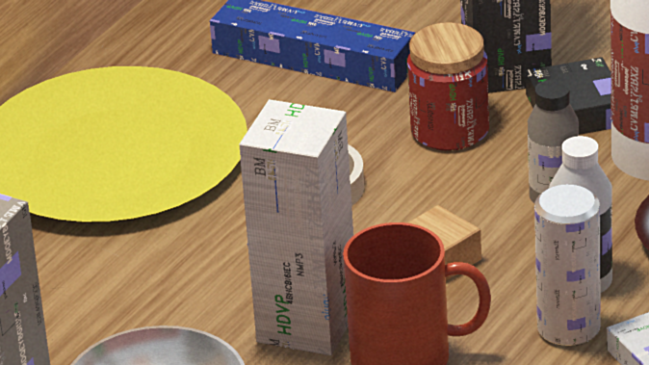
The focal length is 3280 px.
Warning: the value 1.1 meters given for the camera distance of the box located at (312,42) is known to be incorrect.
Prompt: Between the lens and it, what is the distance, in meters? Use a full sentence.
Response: The distance between the lens and the box located at (312,42) is 3.07 meters.

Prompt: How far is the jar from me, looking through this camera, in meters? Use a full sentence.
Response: The jar has a depth from the camera of 2.94 meters.

